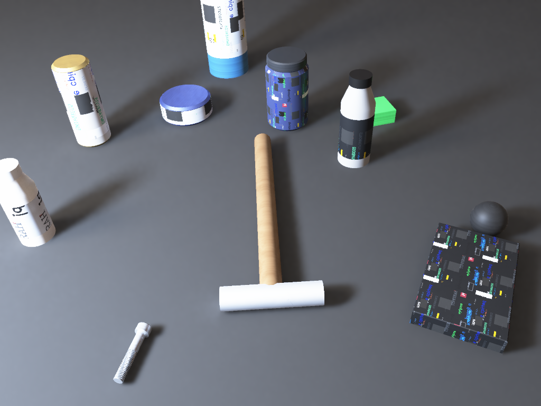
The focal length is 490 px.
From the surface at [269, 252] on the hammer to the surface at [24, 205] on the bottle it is 292 millimetres.
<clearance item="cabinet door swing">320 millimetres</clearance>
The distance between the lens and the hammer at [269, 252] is 562 millimetres.
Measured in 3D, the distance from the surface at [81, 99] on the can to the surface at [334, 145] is 380 millimetres.
